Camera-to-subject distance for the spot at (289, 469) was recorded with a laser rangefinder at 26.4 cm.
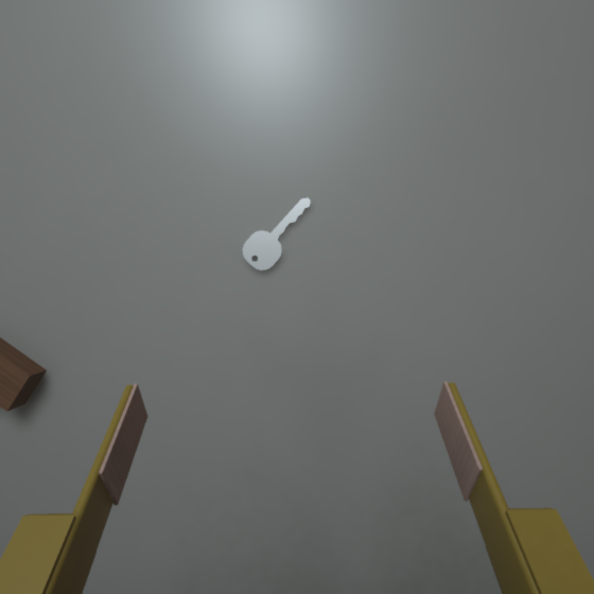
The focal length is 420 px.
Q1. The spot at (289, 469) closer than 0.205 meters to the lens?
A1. no

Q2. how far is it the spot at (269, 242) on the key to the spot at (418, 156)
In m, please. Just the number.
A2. 0.103

